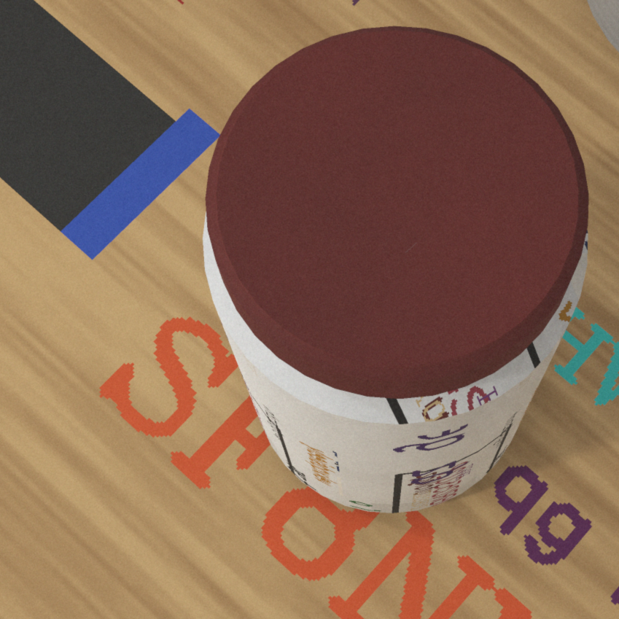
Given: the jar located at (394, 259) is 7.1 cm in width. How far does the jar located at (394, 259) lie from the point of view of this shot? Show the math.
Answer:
True size ≈ 7.1 cm (from the question)
Endpoints: (205, 265), (585, 274)
Size in the image = √((585 − 205)² + (274 − 265)²) = 380 px
Focal length ≈ 1280 px
Distance from the camera = focal length × true size / size in the image = 1280 × 7.1 / 380 = 23.9 cm
